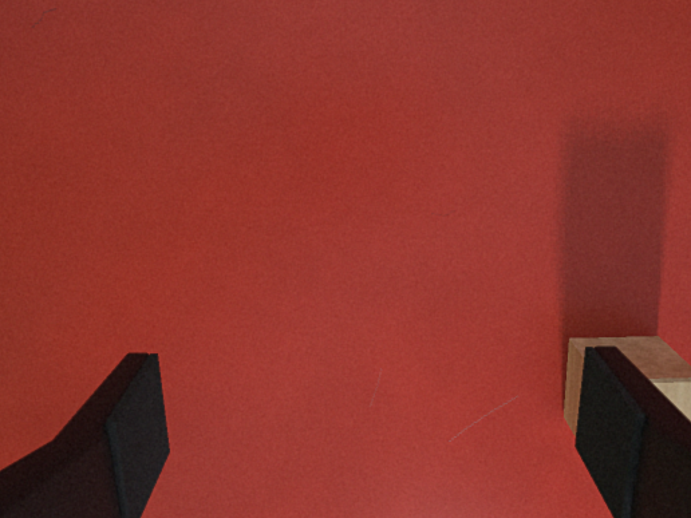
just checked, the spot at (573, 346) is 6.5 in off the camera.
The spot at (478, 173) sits 6.1 in from the camera.
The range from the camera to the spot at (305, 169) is 6.2 in.
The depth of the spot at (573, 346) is 6.5 in.
